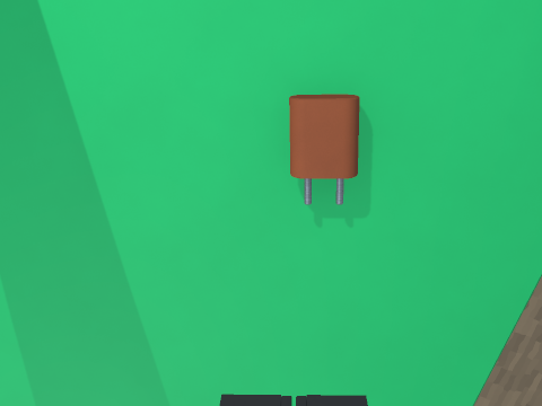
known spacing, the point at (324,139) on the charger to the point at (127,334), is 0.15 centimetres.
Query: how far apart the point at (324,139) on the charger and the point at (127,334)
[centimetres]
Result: That 0.15 centimetres doesn't fit this picture. I'd estimate 19.4 centimetres.
